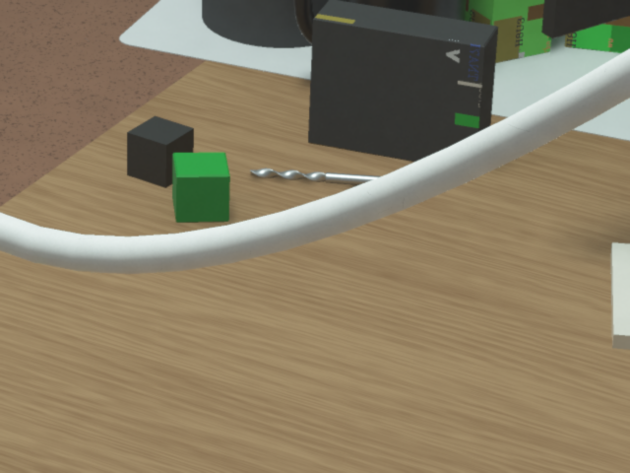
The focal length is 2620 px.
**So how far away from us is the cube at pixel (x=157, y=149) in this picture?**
1.312m

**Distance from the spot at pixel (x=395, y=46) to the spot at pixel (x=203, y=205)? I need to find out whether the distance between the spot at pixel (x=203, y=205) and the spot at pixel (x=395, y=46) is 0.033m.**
0.133m

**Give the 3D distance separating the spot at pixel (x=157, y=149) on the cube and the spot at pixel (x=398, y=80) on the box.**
0.129m

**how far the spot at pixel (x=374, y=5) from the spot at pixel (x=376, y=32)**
0.086m

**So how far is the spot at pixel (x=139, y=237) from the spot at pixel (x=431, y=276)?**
0.332m

